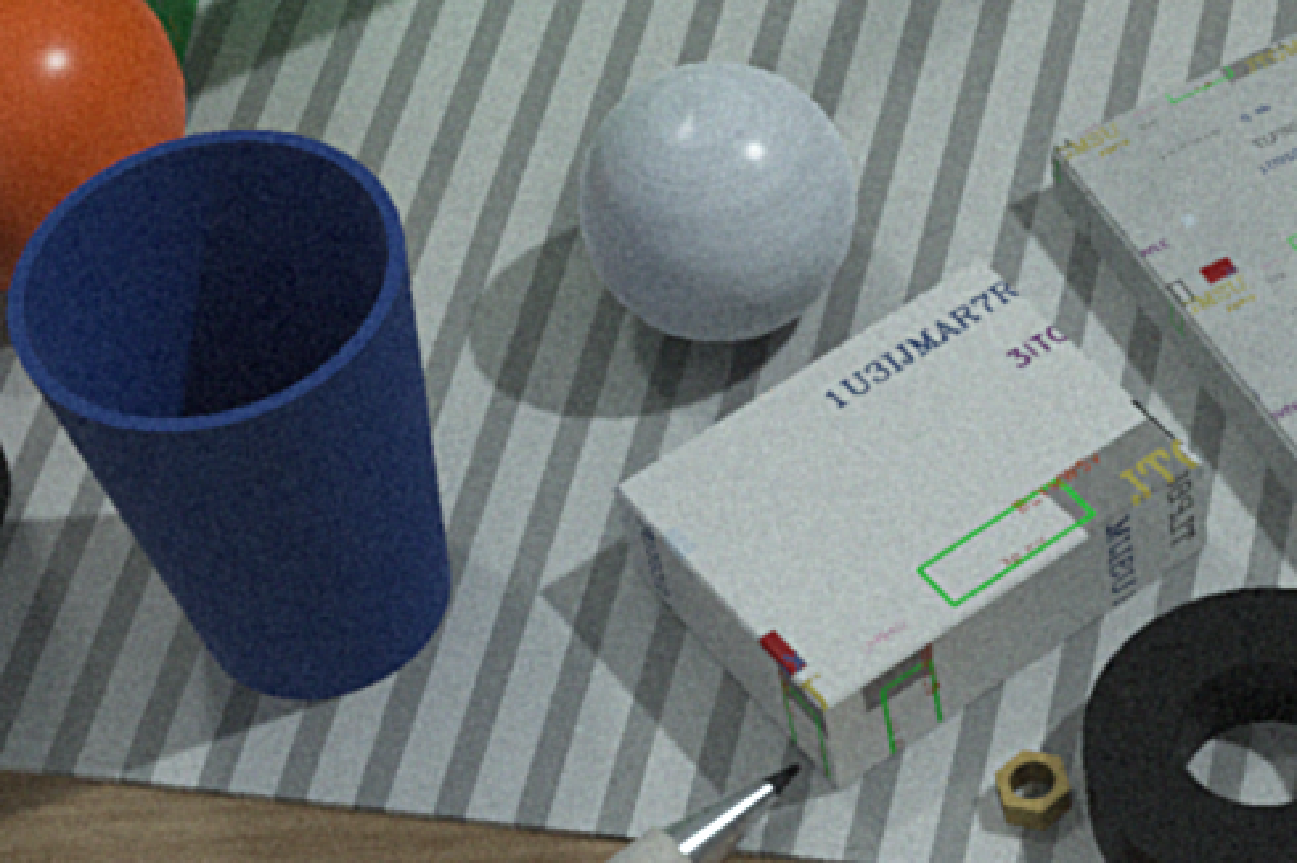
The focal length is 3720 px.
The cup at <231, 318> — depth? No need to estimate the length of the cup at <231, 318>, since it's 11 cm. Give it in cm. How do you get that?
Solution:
Real span: about 11.0 cm, as given
Edges: (125, 158), (436, 632)
Span in pixels = sqrt((436 - 125)^2 + (632 - 158)^2) = 567 px
Distance from the camera = focal length * real span / span in pixels = 3720 * 11.0 / 567 = 72.2 cm
